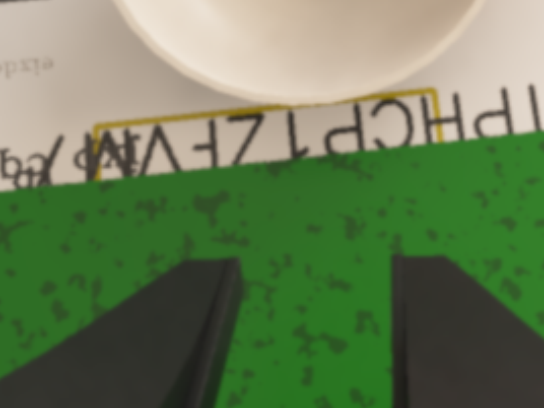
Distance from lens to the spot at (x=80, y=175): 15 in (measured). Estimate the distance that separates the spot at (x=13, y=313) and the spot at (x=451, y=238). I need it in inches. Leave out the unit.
7
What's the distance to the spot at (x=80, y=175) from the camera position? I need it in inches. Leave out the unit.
15
